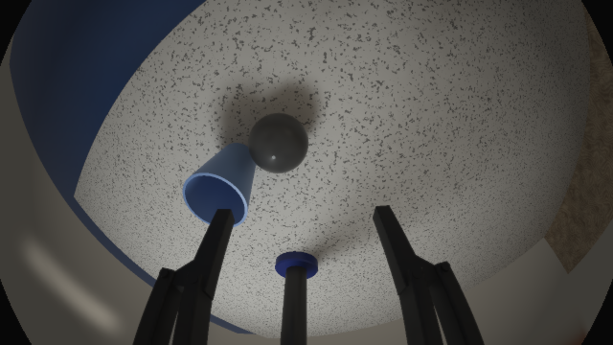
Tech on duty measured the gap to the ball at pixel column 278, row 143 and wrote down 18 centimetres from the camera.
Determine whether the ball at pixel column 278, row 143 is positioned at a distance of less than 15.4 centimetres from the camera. no
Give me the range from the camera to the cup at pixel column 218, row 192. about 23.4 centimetres
